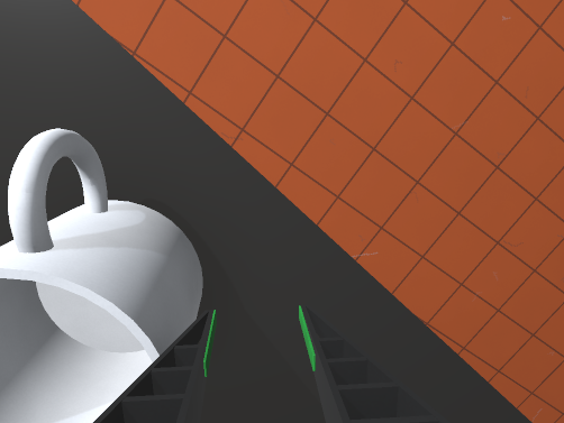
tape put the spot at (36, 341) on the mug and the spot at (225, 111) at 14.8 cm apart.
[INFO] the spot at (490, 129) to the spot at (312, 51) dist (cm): 10.1
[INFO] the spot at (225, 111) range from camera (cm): 18.6
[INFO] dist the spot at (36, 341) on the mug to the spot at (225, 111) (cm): 14.8
